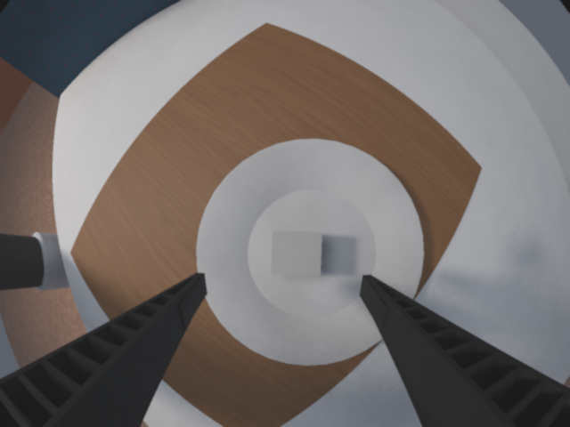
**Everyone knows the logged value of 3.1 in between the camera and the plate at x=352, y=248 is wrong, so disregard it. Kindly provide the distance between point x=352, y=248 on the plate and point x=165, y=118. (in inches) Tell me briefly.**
The direct distance between point x=352, y=248 on the plate and point x=165, y=118 works out to 8.7 in.

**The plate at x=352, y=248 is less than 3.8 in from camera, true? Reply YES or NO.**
NO

